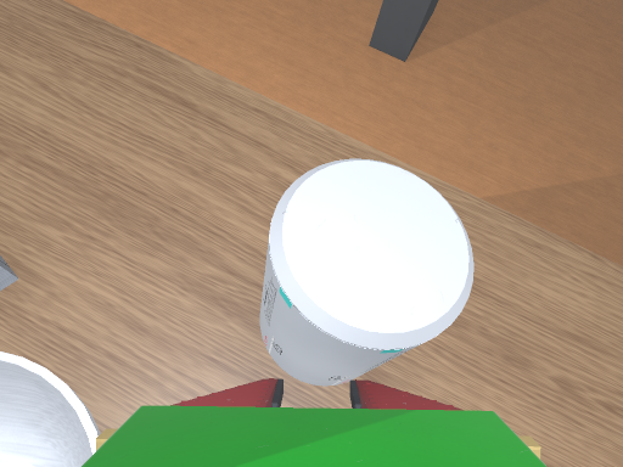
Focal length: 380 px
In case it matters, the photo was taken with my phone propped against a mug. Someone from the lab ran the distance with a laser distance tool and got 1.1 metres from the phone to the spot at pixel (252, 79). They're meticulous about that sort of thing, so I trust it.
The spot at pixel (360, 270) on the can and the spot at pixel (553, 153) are 1.3 metres apart.
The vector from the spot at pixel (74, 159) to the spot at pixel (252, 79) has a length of 1.008 metres.
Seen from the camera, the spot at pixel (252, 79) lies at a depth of 1.1 metres.
